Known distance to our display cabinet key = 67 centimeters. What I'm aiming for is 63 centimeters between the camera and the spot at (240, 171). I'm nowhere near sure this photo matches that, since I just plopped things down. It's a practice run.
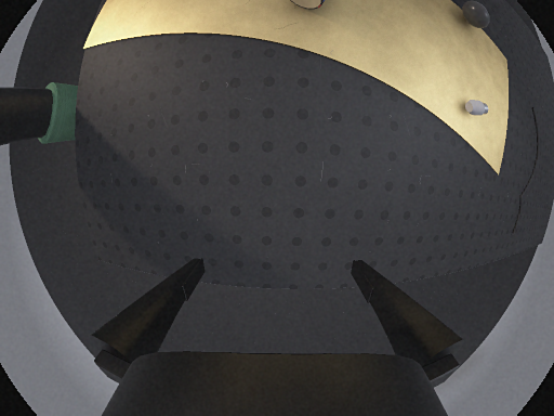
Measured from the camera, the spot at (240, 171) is 16 centimeters away.
